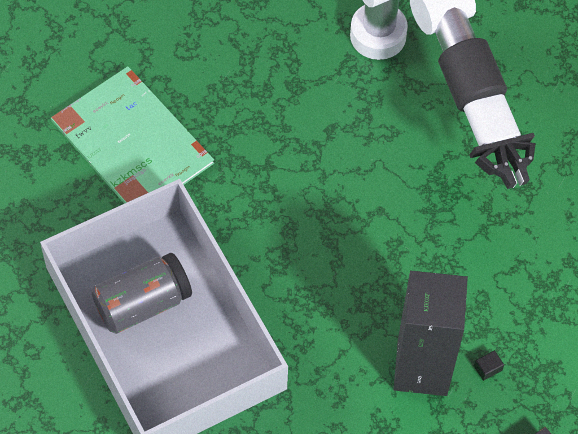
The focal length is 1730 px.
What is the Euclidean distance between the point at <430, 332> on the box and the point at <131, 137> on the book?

Roughly 1.8 ft

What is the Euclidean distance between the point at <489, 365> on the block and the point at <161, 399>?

Roughly 1.4 ft

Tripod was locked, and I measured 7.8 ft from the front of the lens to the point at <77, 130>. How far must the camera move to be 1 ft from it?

6.8 ft

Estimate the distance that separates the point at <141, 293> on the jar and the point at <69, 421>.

Roughly 0.6 ft

